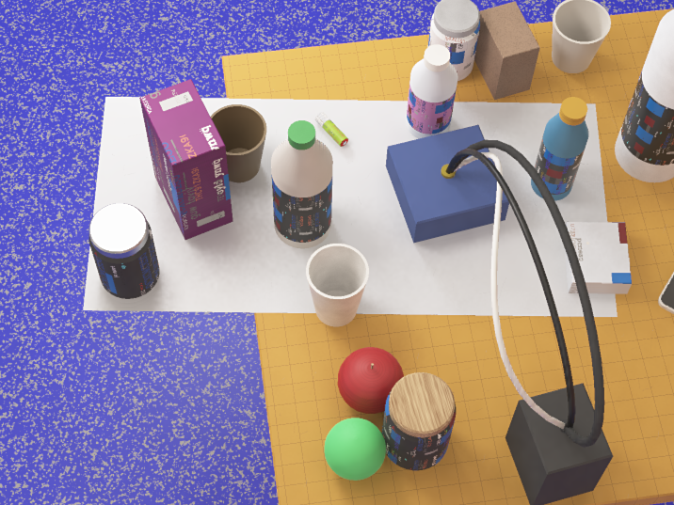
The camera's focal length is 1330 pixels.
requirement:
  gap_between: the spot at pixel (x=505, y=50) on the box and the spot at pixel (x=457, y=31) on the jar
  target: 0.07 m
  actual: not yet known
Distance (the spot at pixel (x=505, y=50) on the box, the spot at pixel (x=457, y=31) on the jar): 0.06 m
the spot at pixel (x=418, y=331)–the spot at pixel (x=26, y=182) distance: 1.15 m
